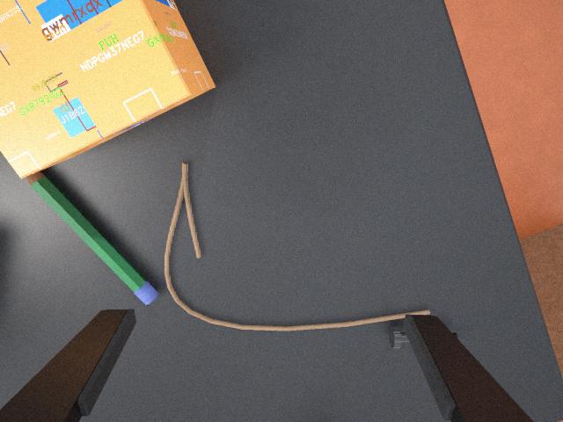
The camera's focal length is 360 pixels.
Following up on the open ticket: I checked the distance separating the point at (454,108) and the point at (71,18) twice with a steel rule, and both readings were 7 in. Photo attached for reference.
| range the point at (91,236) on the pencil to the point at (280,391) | 7 in |
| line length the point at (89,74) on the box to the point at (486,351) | 11 in |
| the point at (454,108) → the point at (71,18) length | 7 in |
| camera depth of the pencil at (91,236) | 8 in |
